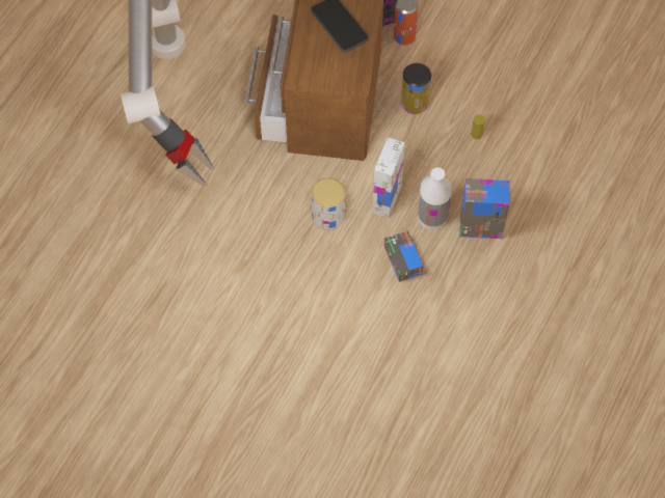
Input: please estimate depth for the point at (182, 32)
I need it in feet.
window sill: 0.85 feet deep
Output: 11.4 feet.
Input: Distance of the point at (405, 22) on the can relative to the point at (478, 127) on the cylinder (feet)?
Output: 1 foot.
